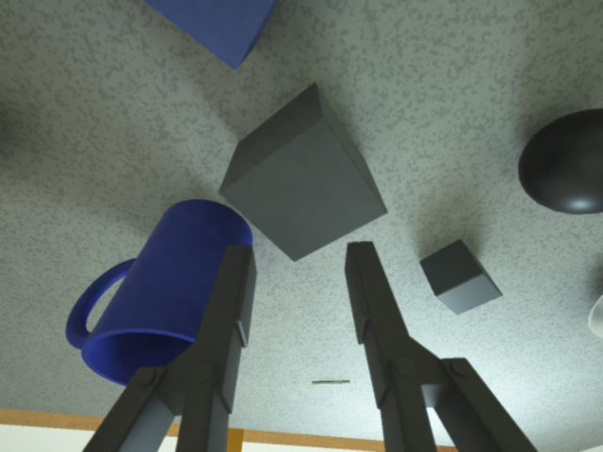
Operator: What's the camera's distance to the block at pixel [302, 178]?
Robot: about 12.5 cm
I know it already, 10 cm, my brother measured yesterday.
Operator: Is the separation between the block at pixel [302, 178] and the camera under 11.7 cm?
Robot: yes
